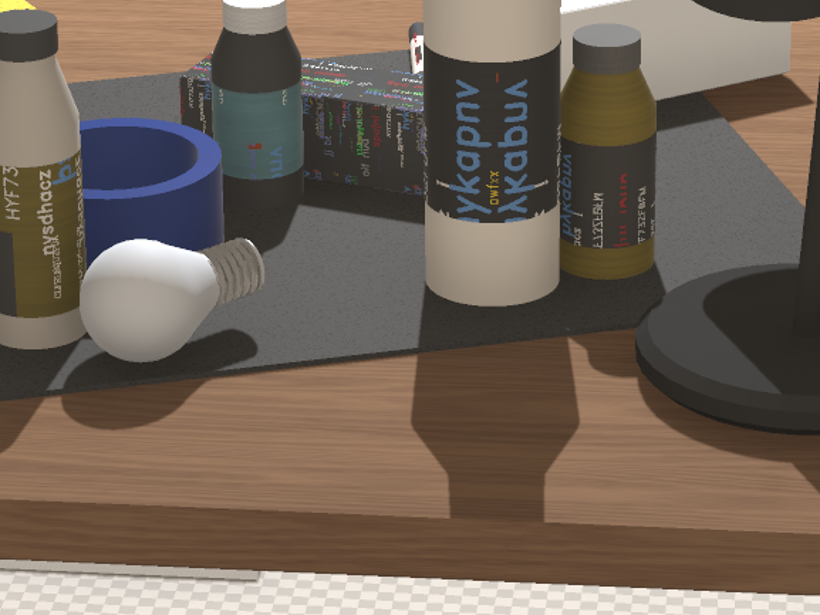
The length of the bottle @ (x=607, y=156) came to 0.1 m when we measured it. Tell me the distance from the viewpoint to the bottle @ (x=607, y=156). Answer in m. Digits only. 1.4
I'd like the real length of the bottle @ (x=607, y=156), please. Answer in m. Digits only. 0.1
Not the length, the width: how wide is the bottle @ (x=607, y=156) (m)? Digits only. 0.04
